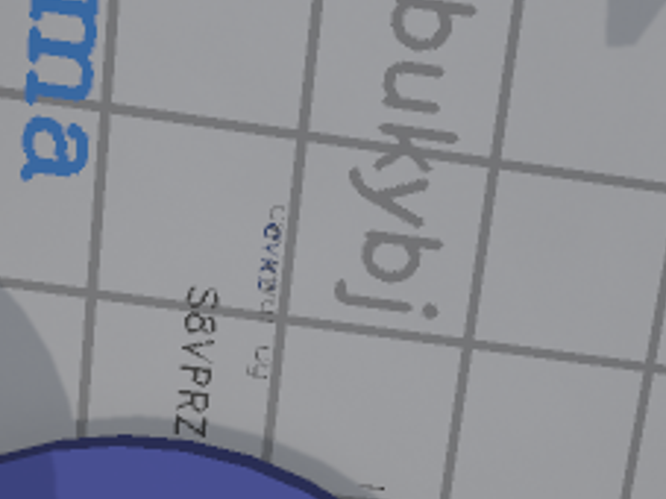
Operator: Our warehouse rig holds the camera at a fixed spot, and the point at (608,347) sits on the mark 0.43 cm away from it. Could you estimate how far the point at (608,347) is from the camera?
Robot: I think there's been a mix-up: it looks like 17.8 cm, not 0.43 cm.
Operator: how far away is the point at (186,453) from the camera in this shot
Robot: about 18.4 cm
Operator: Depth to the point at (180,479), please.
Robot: about 18.5 cm
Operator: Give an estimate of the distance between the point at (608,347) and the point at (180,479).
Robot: about 6.1 cm
